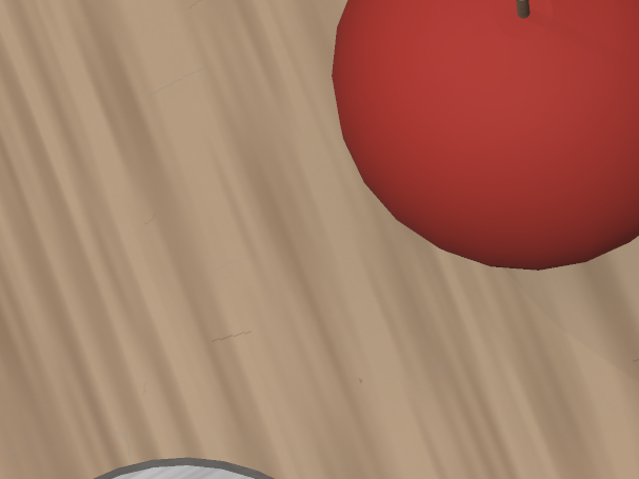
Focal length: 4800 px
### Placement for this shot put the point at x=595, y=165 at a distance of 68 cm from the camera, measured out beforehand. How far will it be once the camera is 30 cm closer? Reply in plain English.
That comes to 38 cm.

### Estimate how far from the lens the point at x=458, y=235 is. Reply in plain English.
69 cm from the camera.

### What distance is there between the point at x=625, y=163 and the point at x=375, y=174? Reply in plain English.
It comes to 4 cm.

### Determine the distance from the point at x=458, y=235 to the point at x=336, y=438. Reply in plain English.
I get 4 cm.

